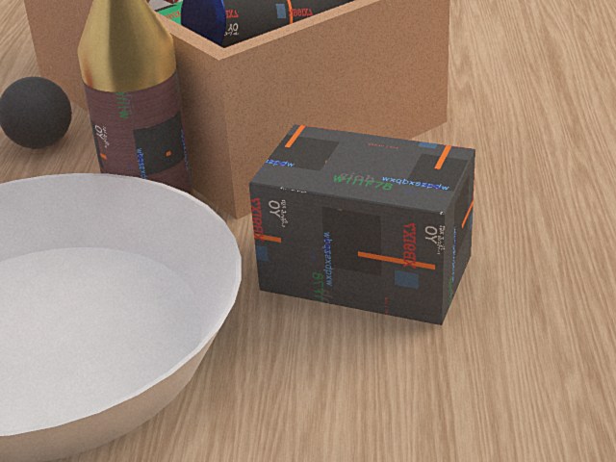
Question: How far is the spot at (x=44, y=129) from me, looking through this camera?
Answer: Its depth is about 78.7 centimetres.

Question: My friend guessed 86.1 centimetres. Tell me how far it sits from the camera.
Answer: Roughly 78.7 centimetres.

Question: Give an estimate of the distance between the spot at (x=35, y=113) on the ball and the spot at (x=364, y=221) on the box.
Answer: My estimate is 31.1 centimetres.

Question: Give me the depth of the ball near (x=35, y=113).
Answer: 78 centimetres.

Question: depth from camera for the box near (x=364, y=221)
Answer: About 59.4 centimetres from the camera.

